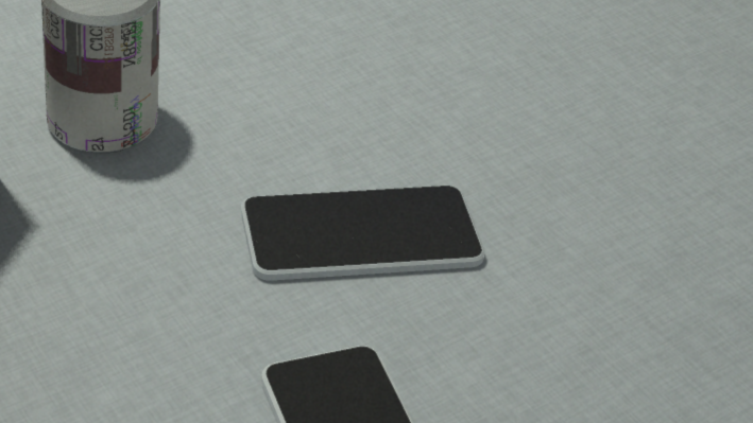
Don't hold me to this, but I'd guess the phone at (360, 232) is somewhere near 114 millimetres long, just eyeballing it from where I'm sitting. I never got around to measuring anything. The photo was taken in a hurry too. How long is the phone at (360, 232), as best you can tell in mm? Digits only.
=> 142
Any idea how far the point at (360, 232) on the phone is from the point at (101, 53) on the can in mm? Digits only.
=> 193
